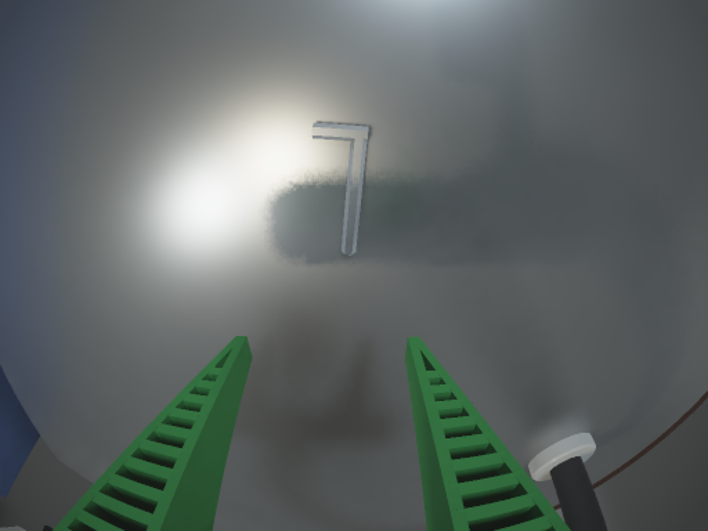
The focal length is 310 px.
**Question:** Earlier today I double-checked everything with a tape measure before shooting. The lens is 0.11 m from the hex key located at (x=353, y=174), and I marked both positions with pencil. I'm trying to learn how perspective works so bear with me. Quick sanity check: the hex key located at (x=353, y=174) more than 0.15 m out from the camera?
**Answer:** No

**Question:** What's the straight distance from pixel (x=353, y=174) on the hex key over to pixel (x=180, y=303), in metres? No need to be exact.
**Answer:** 0.11 m

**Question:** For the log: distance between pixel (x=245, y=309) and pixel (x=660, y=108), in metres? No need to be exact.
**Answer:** 0.24 m

